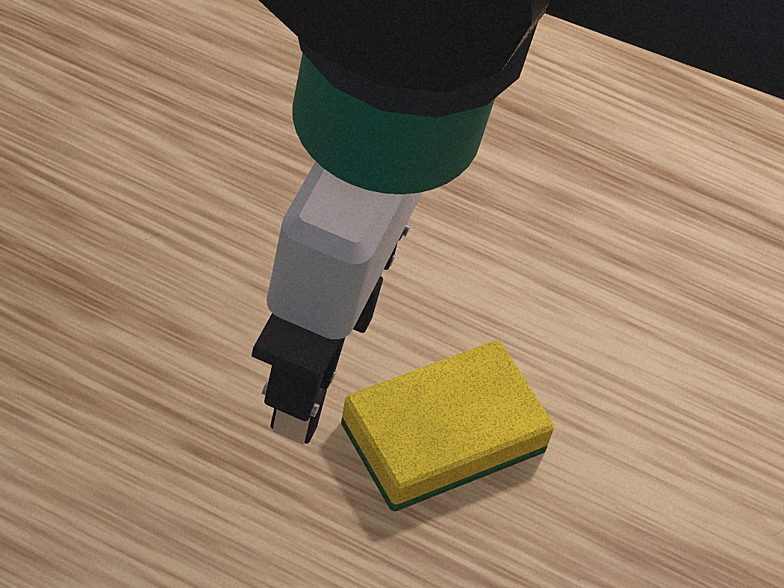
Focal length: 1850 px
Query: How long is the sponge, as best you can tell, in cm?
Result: 9.4
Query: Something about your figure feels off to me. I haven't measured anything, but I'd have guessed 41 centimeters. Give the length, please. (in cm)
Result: 9.4
